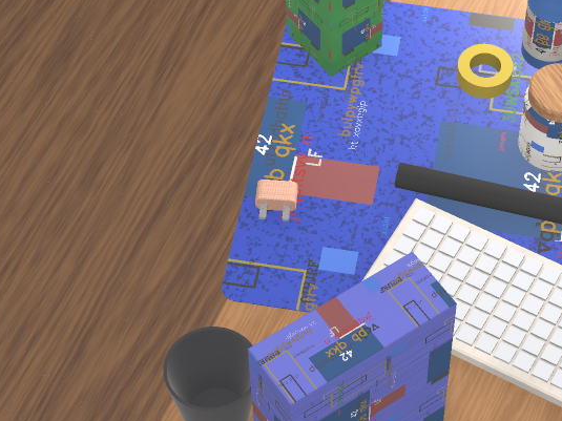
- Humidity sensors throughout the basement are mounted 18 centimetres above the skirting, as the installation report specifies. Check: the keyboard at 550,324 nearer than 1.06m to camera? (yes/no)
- no
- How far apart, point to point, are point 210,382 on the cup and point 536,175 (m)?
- 0.39m
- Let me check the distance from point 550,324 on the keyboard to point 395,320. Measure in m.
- 0.28m
